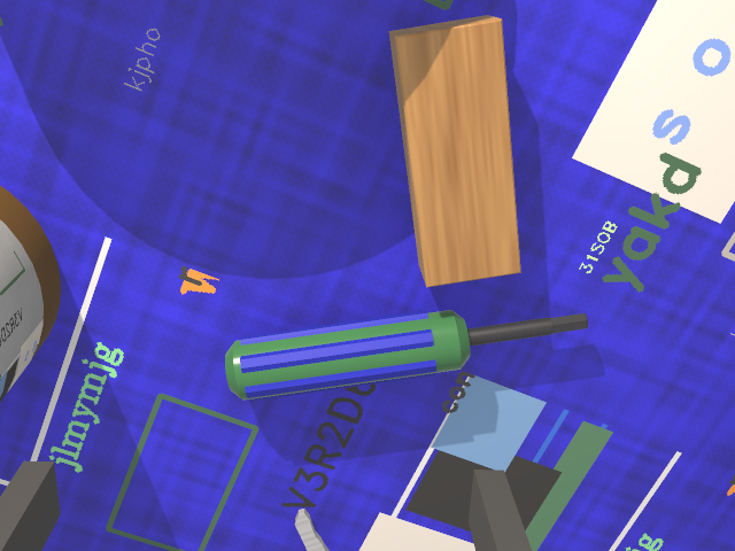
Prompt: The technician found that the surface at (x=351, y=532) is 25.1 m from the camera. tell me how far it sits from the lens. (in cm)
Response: I think there's been a mix-up: it looks like 25.1 centimeters, not 25.1 m.

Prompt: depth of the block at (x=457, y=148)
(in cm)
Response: 18.8 centimeters

